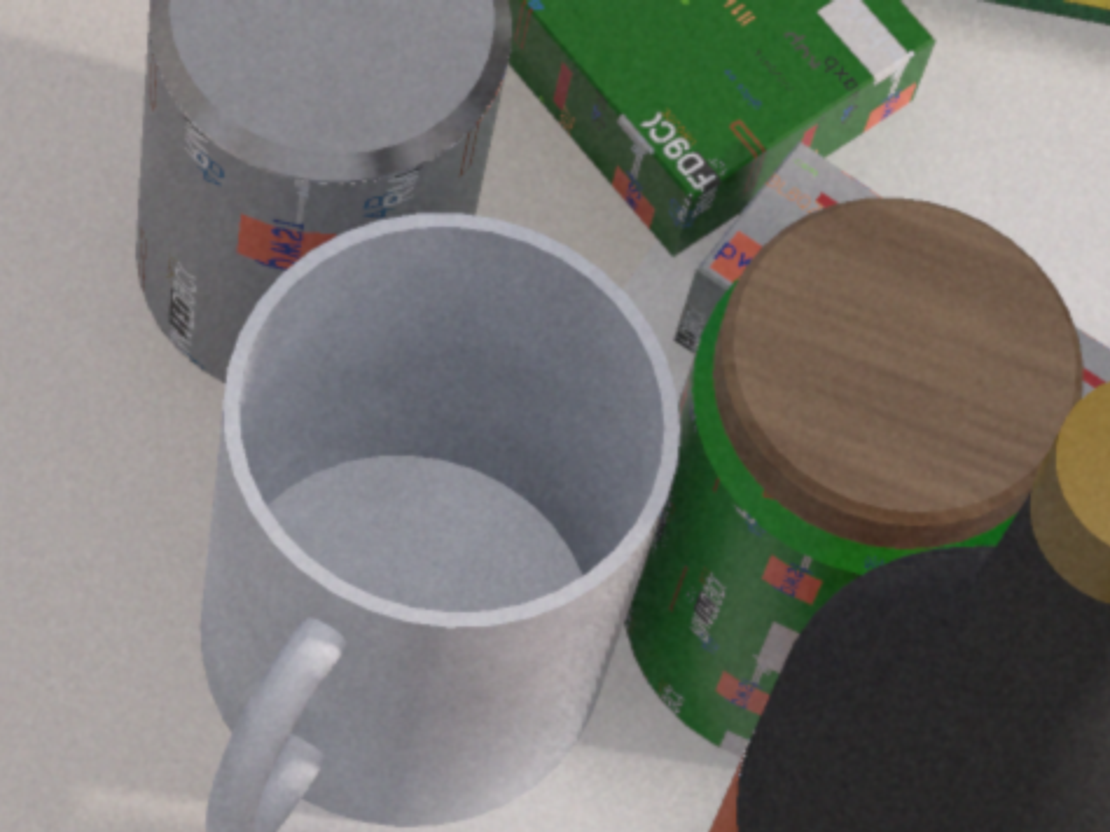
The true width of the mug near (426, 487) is 3.4 in.
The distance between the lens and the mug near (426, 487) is 36.5 in.
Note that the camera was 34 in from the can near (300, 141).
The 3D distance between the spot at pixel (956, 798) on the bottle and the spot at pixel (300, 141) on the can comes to 9.3 in.
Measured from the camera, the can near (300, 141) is 34 in away.
